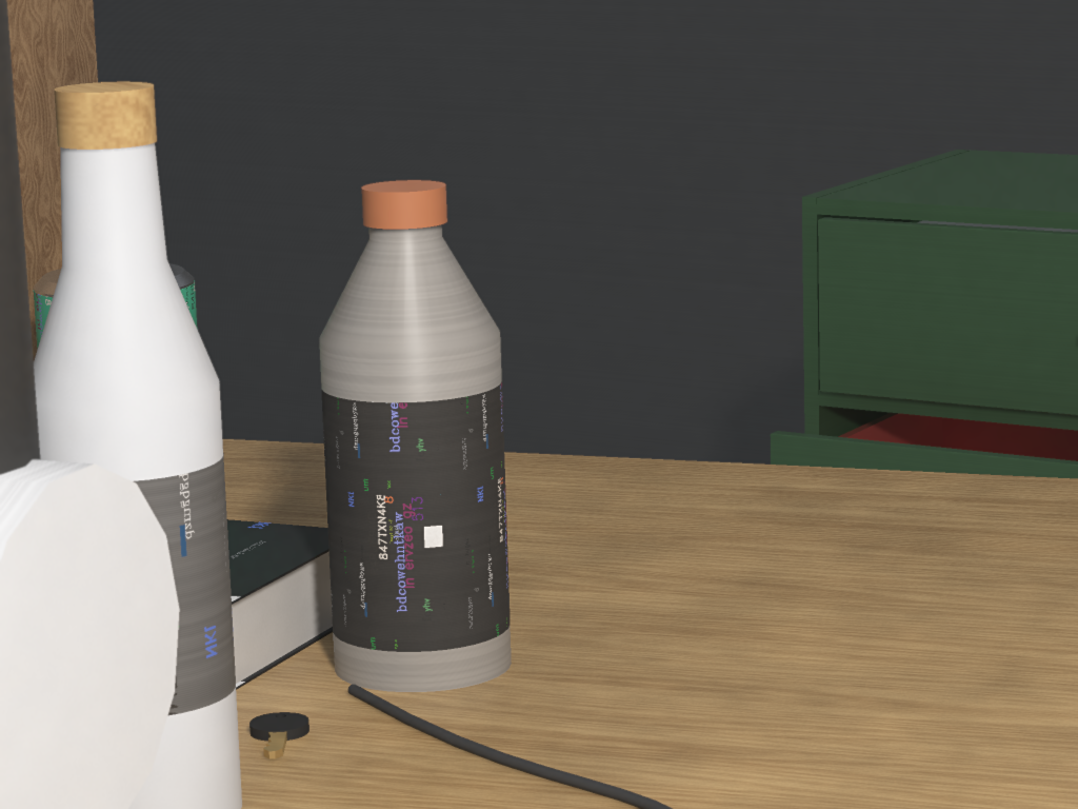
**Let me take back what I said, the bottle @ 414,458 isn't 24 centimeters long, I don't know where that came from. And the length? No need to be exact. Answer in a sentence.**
I make the bottle @ 414,458 about 18 centimeters.

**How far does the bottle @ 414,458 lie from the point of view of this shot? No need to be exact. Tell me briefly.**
Looks like 105 centimeters.

